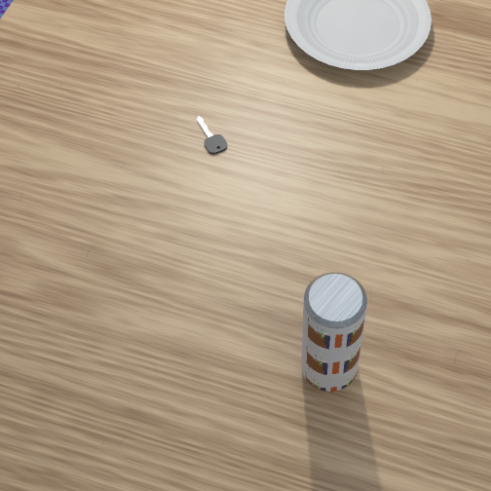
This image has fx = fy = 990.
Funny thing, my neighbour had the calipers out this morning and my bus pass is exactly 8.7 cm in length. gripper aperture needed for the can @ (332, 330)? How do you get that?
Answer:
Distance from the camera ≈ 83.3 cm
Endpoints: (302, 330), (362, 332)
Size in the image = √((362 − 302)² + (332 − 330)²) = 60 px
Physical size = distance from the camera × size in the image ÷ focal length = 83.3 × 60 ÷ 990 = 5.0 cm
